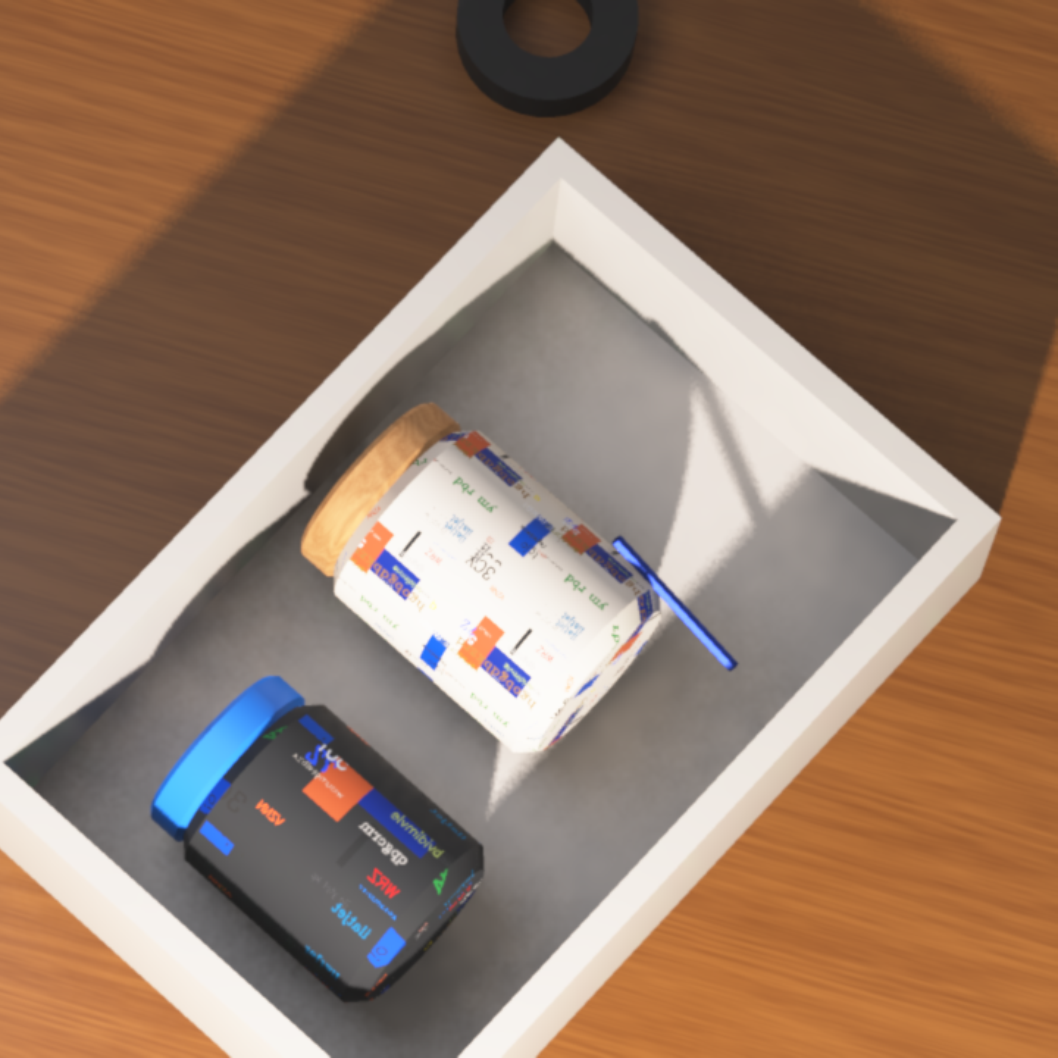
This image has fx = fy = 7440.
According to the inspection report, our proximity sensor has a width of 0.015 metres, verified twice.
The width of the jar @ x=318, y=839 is 0.07 metres.
